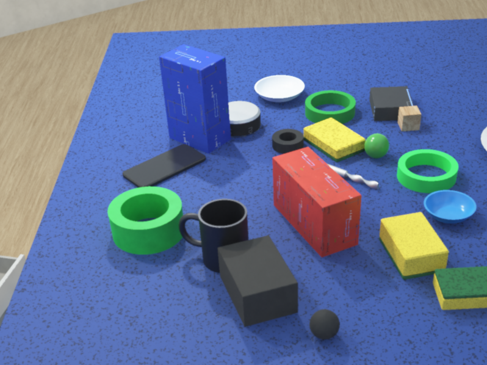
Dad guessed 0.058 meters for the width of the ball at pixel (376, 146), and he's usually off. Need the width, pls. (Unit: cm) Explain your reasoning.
Distance ≈ 128.1 cm
Edges: (364, 145), (389, 145)
Span in the image = 389 − 364 = 25 px
Focal length ≈ 740 px
Physical span = distance × span in the image / focal length = 128.1 × 25 / 740 = 4.3 cm
